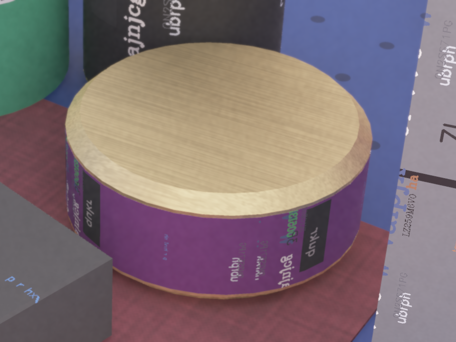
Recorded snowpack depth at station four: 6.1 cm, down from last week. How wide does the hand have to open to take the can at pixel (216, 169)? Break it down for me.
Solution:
Distance ≈ 35.5 cm
Opposite edges: (65, 150), (365, 190)
Size in the image = sqrt((365 - 65)^2 + (190 - 150)^2) = 303 px
Focal length ≈ 1310 px
Physical size = distance * size in the image / focal length = 35.5 * 303 / 1310 = 8.2 cm
